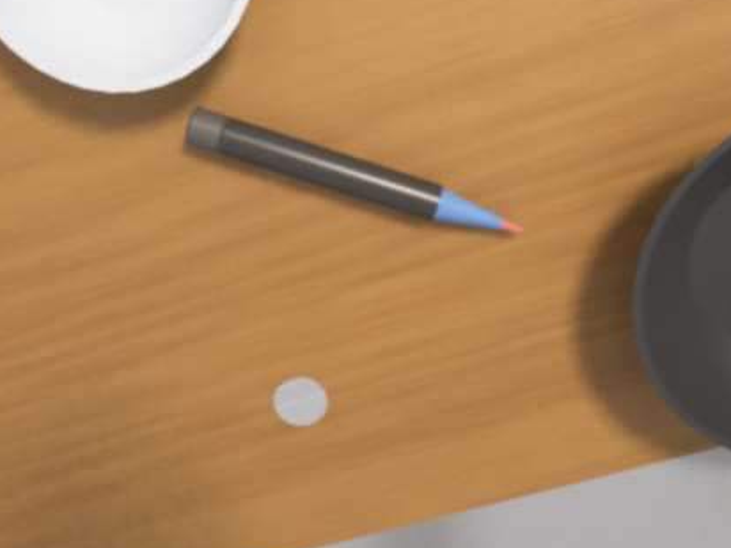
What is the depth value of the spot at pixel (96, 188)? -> Somewhere near 28.8 centimetres.
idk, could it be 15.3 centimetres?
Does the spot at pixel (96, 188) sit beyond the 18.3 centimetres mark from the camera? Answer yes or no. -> yes
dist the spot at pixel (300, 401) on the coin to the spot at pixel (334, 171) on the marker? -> About 9.8 centimetres.
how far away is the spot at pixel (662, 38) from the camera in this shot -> Estimated at 26.2 centimetres.
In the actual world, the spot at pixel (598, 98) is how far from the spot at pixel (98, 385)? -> roughly 21.9 centimetres
